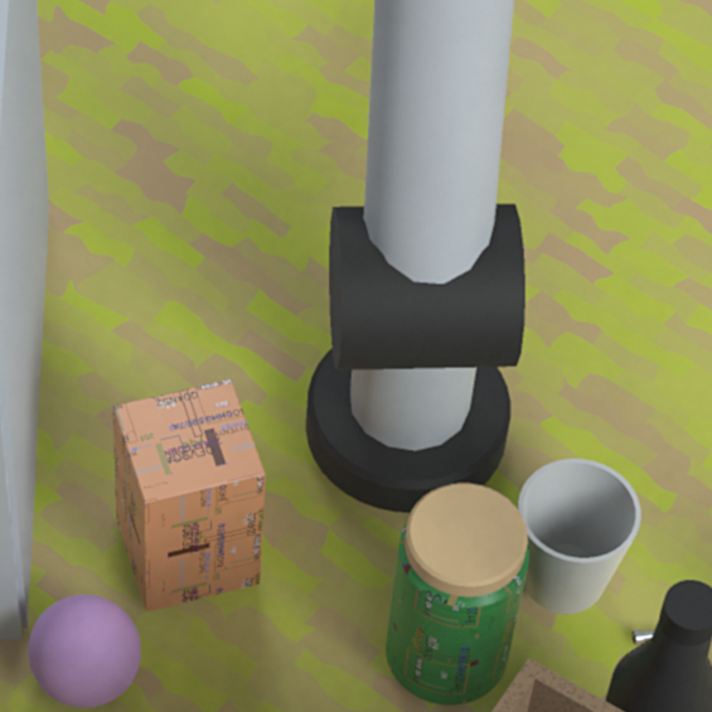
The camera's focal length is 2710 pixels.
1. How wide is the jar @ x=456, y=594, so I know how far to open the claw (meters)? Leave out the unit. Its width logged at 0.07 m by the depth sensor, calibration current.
0.07
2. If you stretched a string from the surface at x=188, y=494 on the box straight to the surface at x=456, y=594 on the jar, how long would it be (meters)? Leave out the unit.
0.16
